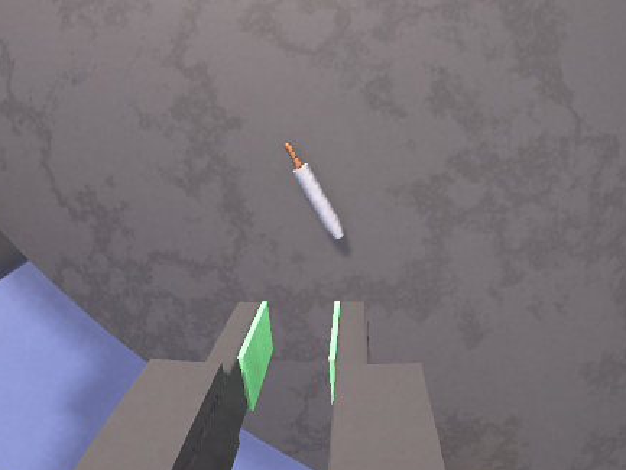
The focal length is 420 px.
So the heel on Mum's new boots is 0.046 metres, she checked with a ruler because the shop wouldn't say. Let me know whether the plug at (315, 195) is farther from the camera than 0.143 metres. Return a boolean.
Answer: True
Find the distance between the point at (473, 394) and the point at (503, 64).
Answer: 0.207 metres.
